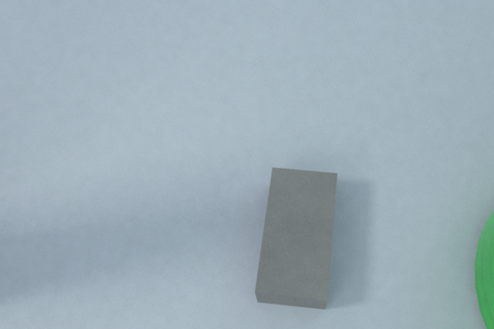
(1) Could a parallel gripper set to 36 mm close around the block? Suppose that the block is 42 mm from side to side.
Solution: no
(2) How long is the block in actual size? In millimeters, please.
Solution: 86
